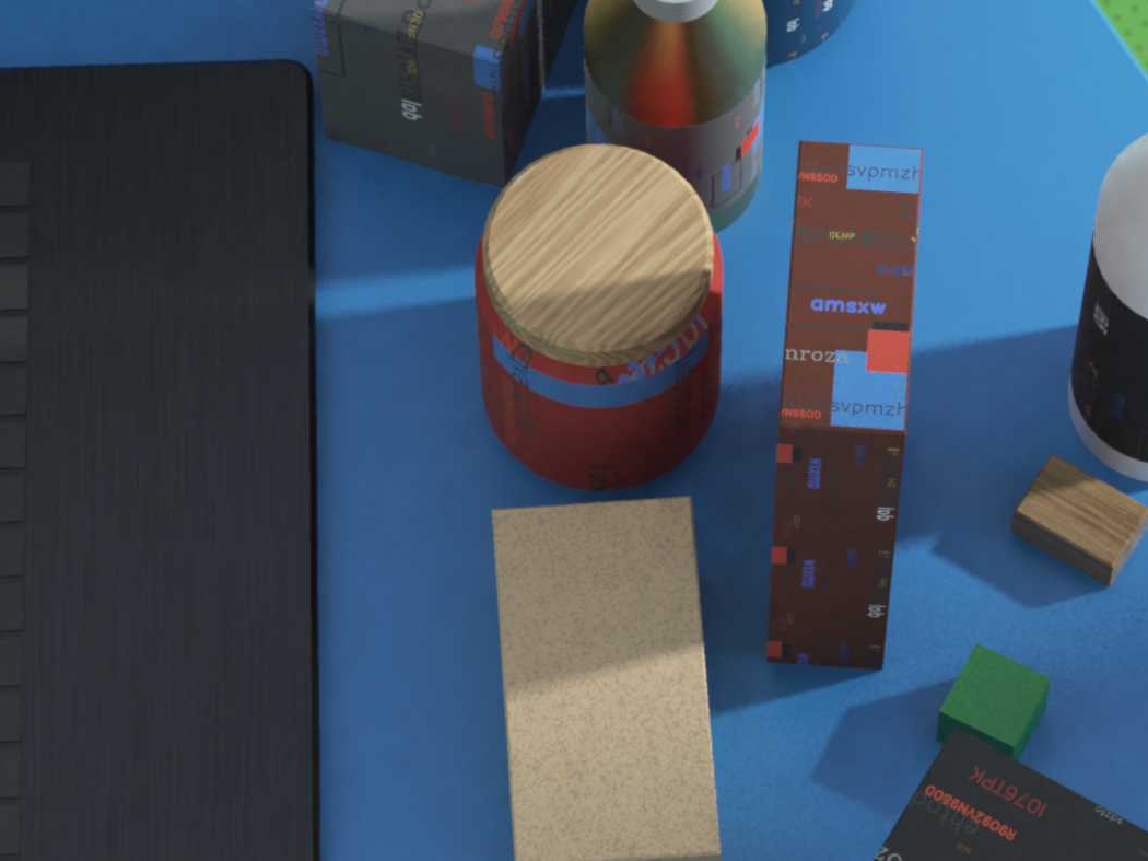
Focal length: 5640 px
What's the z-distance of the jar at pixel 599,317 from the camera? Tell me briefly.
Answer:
Somewhere near 1.75 m.
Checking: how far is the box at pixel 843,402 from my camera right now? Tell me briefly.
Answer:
Somewhere near 1.65 m.
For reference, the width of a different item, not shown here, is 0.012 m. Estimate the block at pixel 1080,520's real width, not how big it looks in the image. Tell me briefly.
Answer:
roughly 0.04 m
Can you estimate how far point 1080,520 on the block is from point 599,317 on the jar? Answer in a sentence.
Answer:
It's about 0.18 m.
